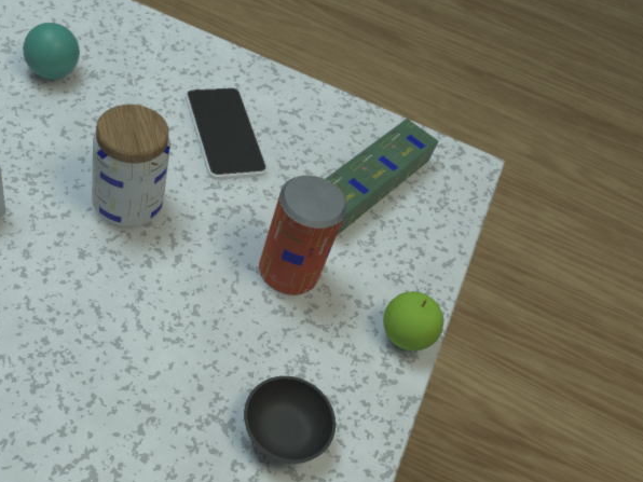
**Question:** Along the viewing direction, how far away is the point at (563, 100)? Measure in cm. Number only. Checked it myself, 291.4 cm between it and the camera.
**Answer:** 291.4

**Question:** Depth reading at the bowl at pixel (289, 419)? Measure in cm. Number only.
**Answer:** 90

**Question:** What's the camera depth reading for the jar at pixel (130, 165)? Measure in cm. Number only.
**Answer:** 92.6

